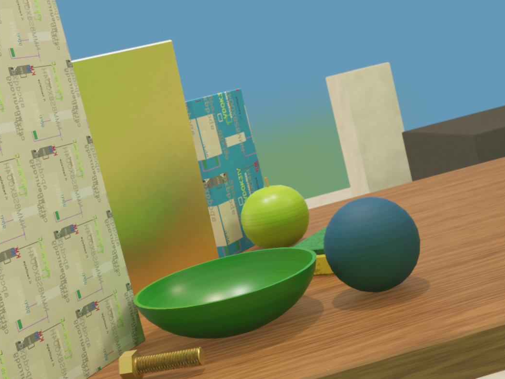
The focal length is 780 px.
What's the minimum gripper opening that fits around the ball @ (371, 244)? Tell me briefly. About 0.068 metres across.
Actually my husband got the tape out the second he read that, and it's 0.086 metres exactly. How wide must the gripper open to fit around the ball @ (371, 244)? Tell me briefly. 0.086 metres, as you mentioned.
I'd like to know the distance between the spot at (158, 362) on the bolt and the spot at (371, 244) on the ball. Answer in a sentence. I get 0.214 metres.
